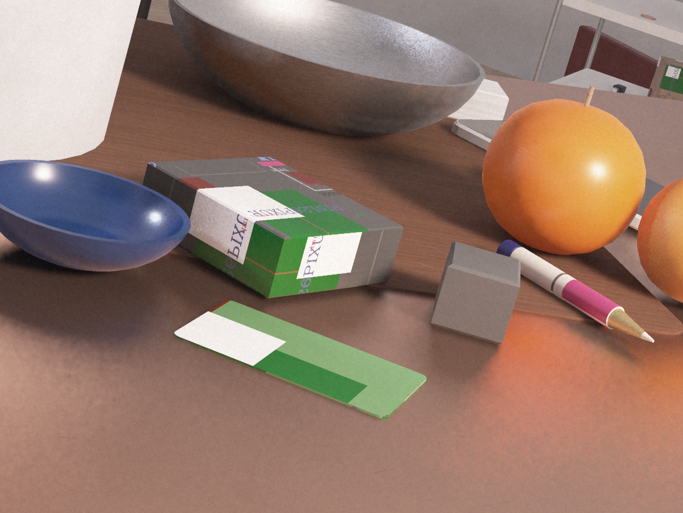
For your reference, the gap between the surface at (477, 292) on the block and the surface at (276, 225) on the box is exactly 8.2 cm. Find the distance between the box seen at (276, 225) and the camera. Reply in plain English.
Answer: The depth is 69.5 cm.
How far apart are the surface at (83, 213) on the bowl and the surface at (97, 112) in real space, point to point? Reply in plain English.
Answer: Straight line: 10.2 cm.
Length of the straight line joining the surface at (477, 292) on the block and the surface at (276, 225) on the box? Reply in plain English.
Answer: I get 8.2 cm.
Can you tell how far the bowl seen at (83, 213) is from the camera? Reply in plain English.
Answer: That's 70.8 cm.
